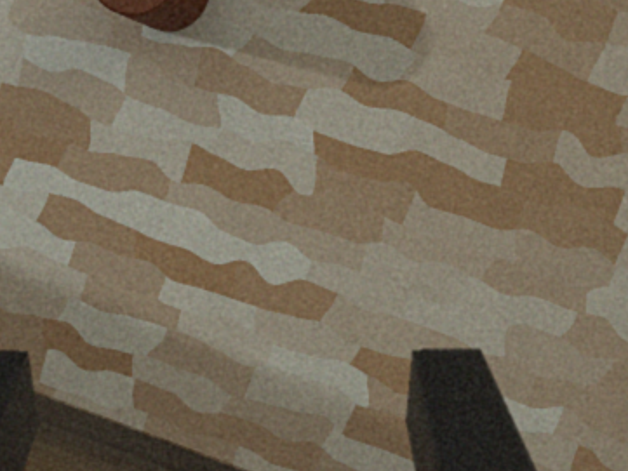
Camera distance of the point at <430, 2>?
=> 33.8 cm.
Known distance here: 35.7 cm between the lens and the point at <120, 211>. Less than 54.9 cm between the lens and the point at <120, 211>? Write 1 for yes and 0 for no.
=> 1
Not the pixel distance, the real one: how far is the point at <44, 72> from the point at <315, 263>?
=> 13.4 cm.
